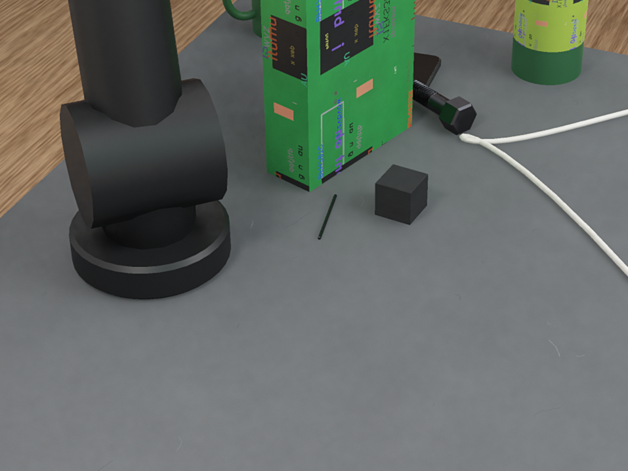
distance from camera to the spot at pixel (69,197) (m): 1.44
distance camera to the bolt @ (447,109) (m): 1.52
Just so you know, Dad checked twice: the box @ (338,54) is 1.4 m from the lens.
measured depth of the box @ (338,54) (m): 1.4
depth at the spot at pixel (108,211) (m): 1.27
